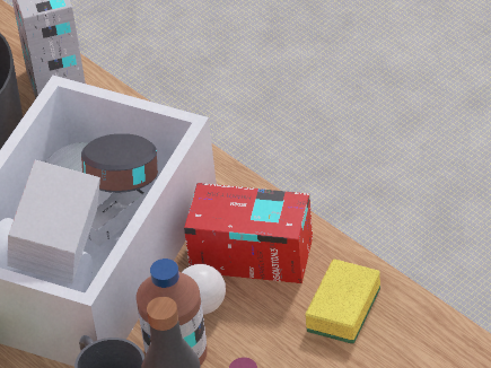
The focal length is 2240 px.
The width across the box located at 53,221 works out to 0.08 meters.
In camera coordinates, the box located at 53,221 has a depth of 2.41 meters.
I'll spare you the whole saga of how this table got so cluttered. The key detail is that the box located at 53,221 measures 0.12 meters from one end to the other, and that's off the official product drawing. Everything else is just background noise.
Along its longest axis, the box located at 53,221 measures 0.12 meters.
